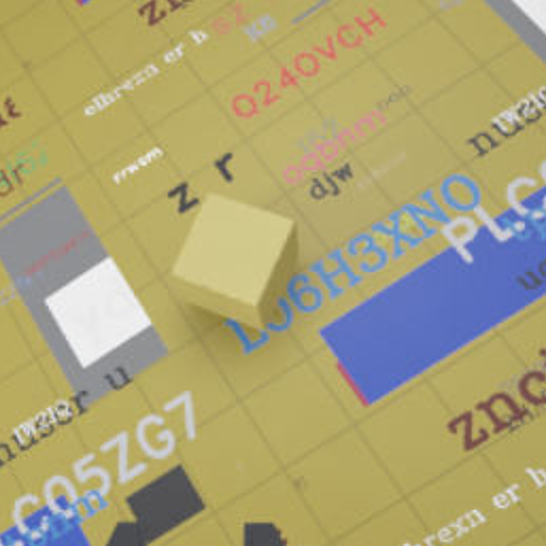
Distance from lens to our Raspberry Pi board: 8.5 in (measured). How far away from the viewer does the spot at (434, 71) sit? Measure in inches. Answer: ~15 in
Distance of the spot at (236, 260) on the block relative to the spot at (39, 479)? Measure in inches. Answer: ~5.8 in
